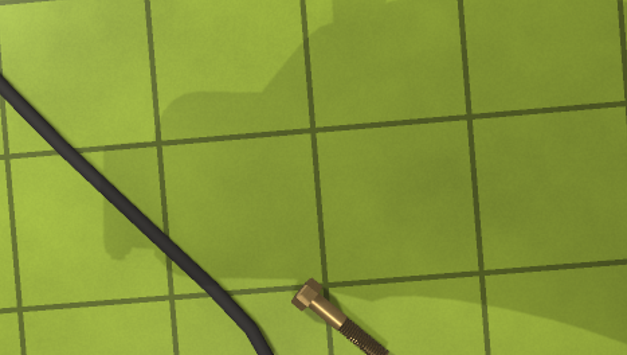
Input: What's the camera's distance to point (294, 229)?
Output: 25.5cm
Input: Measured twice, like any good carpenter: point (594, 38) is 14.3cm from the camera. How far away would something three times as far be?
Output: 42.9cm
